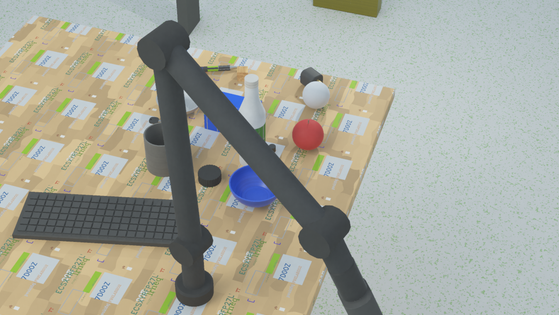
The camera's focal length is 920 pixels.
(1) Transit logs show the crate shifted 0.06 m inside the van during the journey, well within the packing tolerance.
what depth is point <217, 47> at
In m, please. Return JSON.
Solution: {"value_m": 3.55}
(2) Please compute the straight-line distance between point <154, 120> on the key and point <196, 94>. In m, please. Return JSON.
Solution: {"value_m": 0.81}
